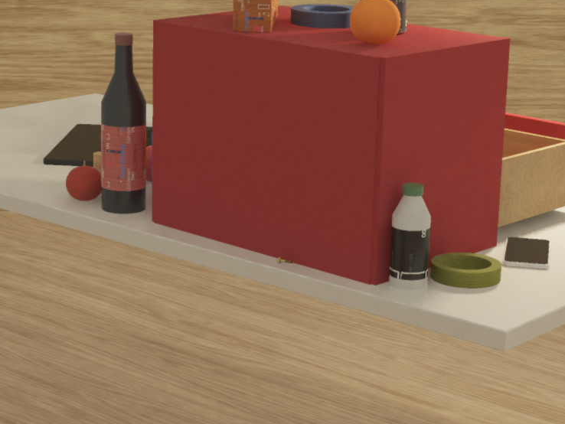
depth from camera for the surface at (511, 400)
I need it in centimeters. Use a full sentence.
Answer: Seen from the camera, the surface at (511, 400) lies at a depth of 356cm.
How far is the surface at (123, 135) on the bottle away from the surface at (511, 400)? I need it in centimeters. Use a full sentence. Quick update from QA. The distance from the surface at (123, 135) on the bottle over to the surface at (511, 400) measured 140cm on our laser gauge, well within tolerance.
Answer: A string stretched from the surface at (123, 135) on the bottle to the surface at (511, 400) would measure 140cm.
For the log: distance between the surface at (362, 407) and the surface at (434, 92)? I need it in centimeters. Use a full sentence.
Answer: As the crow flies, the surface at (362, 407) to the surface at (434, 92) is 138cm.
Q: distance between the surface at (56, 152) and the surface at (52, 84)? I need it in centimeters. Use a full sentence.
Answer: The Euclidean distance from the surface at (56, 152) to the surface at (52, 84) measures 205cm.
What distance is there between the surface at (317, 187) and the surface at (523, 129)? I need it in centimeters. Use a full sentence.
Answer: The distance from the surface at (317, 187) to the surface at (523, 129) is 58cm.
